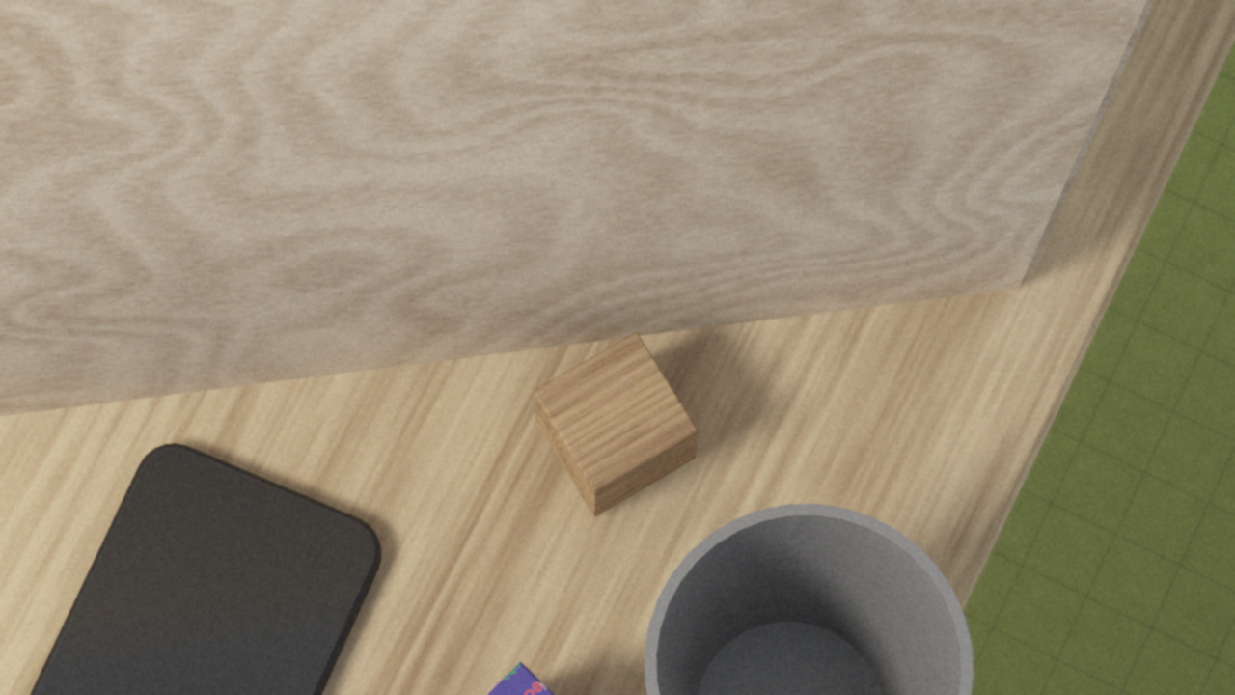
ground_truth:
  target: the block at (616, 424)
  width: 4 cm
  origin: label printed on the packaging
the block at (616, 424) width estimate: 4 cm
